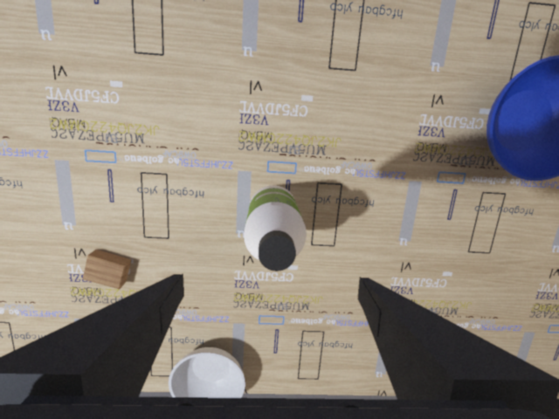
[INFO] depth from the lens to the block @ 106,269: 0.363 m
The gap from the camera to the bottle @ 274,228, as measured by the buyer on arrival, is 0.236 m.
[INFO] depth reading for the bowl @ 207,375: 0.393 m
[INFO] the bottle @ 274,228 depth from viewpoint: 0.236 m
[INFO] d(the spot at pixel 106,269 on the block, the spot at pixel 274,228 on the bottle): 0.21 m
